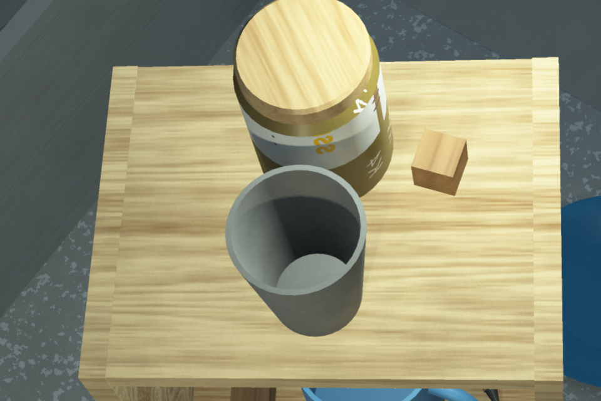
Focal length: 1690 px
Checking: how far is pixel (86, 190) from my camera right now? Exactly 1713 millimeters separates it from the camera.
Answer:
1713 millimeters
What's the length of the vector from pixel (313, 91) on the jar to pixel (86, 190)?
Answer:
About 904 millimeters
